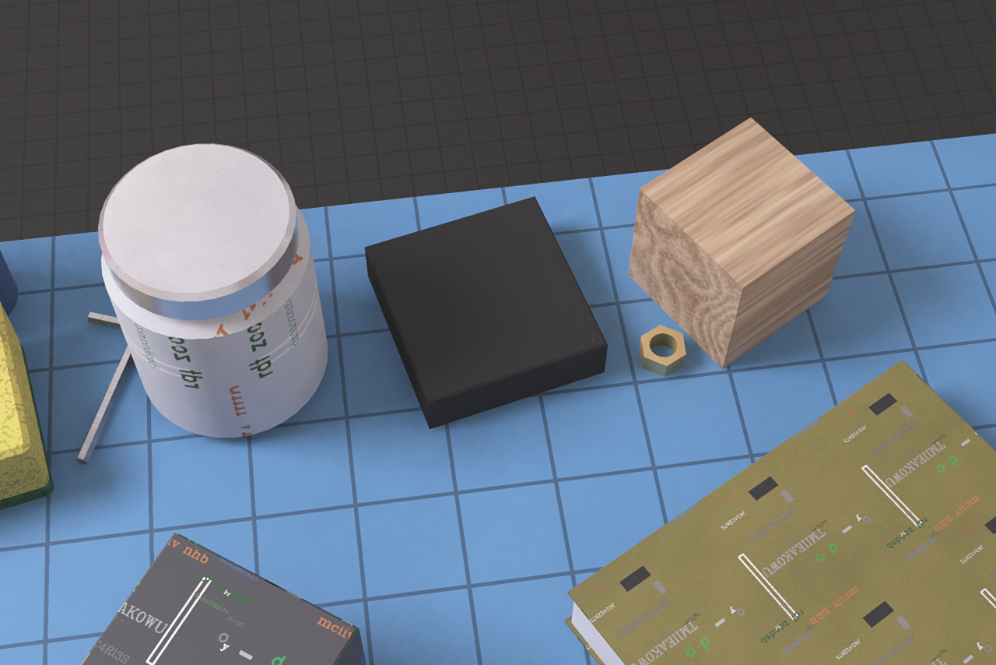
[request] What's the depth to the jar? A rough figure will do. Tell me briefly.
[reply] 0.48 meters.
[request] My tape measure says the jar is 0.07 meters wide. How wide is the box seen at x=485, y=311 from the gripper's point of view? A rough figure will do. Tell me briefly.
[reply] 0.07 meters
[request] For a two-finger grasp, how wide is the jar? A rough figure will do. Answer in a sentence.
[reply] The stated value is 0.07 meters.
